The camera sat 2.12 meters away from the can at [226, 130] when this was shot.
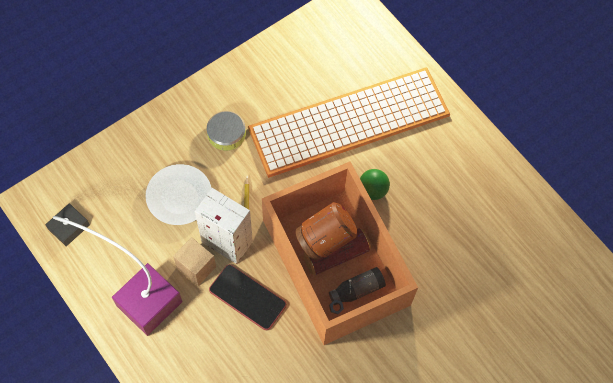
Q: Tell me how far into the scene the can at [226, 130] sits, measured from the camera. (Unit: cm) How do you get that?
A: Distance = 212.0 cm, as given
So the depth is 212.0 cm.
